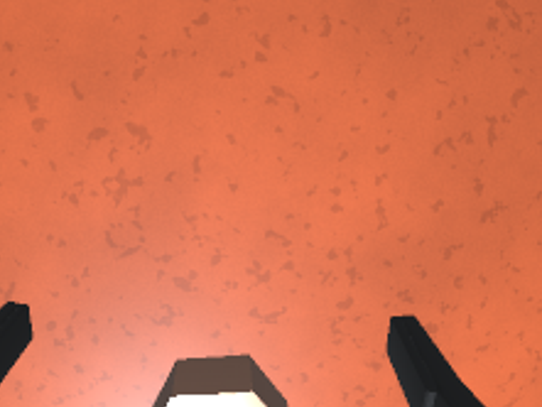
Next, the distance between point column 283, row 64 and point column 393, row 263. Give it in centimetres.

6.6cm.

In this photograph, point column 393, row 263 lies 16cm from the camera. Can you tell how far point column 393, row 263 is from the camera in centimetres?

16cm.

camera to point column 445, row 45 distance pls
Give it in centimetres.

14.4cm.

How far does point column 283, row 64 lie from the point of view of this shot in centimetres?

14.2cm.

